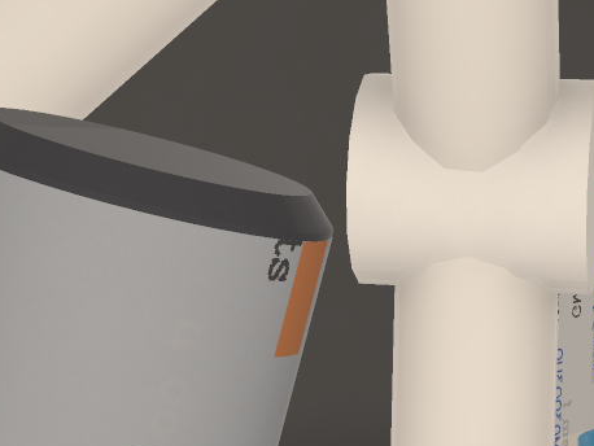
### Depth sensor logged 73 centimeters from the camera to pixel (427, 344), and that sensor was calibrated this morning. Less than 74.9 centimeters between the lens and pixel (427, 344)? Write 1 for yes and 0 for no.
1

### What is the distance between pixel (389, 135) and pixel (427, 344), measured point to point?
I get 6.7 centimeters.

